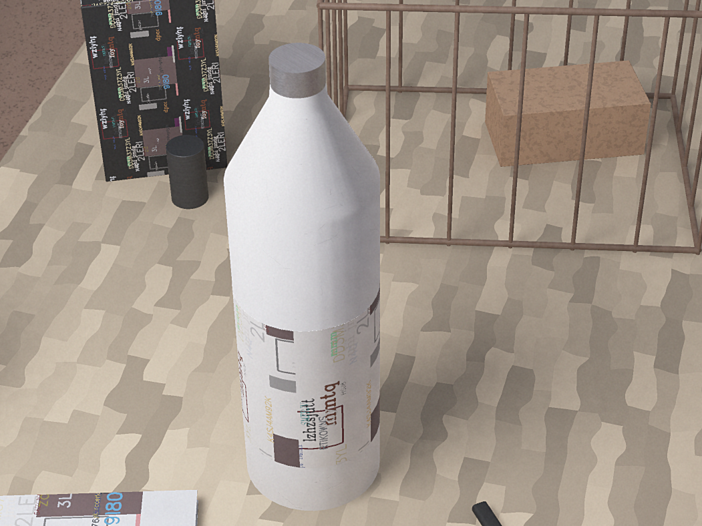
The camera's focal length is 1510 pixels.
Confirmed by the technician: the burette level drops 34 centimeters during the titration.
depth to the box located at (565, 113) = 122.3 centimeters
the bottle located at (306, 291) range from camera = 84.9 centimeters
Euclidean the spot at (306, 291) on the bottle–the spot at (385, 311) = 27.1 centimeters
